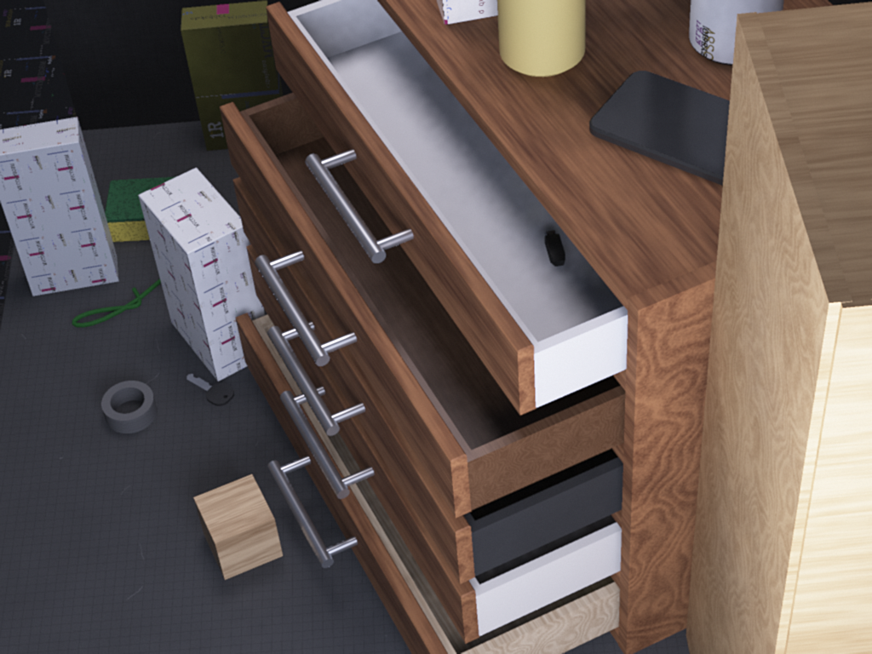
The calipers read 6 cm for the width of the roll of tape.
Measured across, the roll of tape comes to 6 cm.
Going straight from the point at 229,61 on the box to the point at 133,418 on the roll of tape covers 52 cm.
